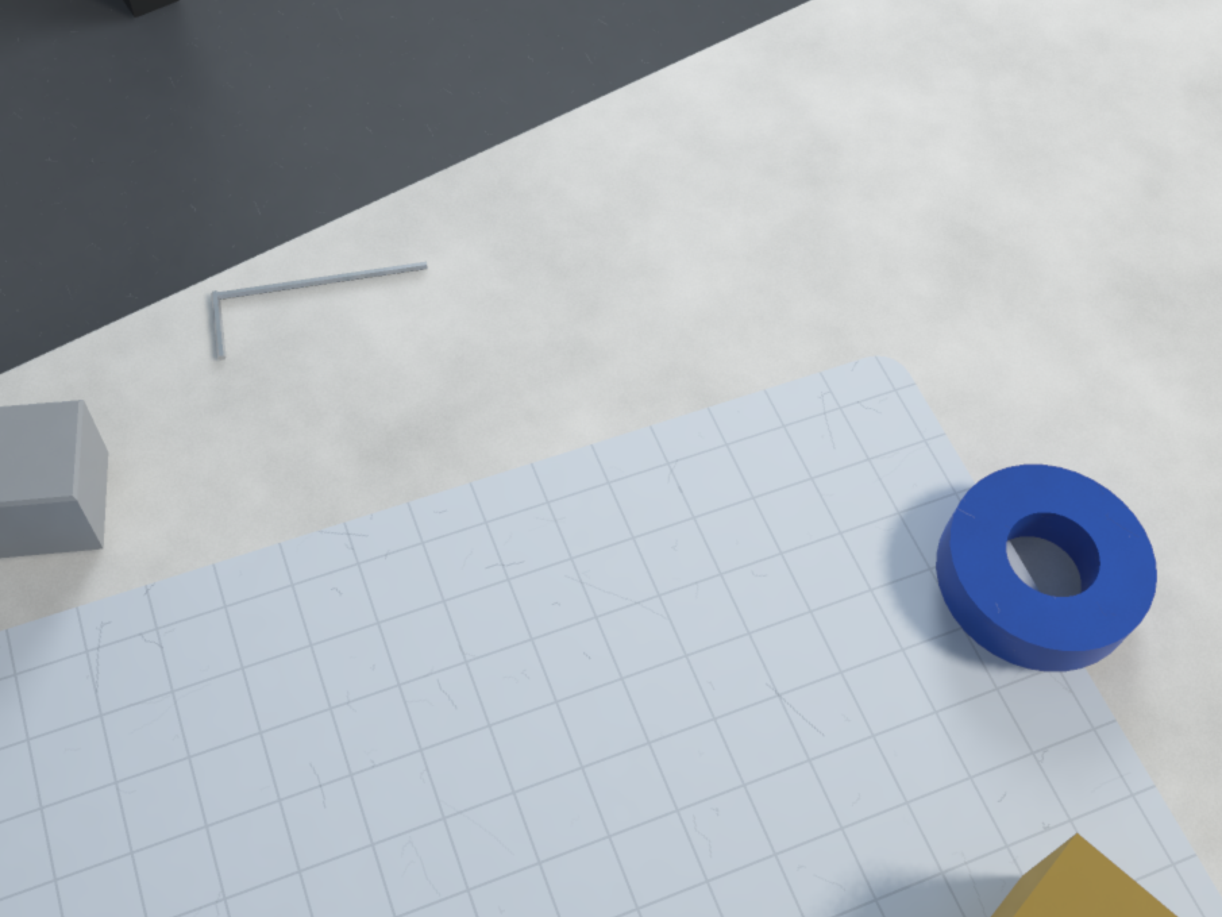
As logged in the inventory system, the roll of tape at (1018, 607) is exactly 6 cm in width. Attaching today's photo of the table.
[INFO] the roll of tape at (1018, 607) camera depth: 41.3 cm
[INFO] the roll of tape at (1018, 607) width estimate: 6 cm
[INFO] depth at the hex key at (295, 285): 48.4 cm
